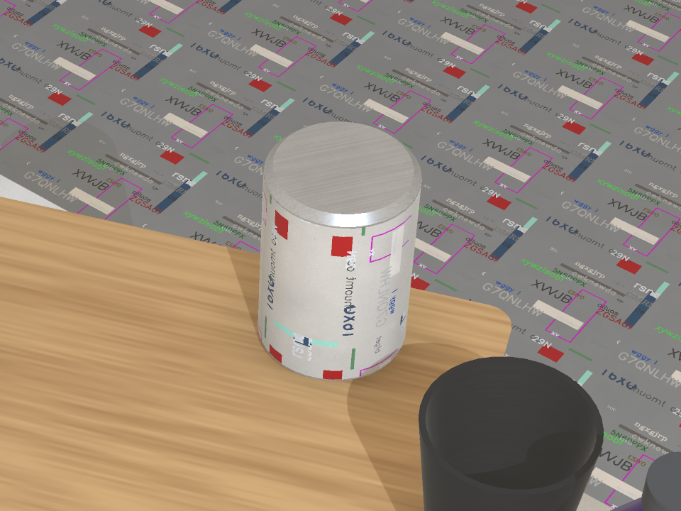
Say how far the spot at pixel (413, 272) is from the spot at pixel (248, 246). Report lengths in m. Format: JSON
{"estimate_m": 0.197}
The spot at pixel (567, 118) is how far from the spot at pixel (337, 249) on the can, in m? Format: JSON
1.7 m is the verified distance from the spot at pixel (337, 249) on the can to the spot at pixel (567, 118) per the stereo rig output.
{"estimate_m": 1.7}
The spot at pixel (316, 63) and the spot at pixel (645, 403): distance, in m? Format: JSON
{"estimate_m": 0.685}
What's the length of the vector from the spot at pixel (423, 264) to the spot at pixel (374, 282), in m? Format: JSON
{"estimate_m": 1.439}
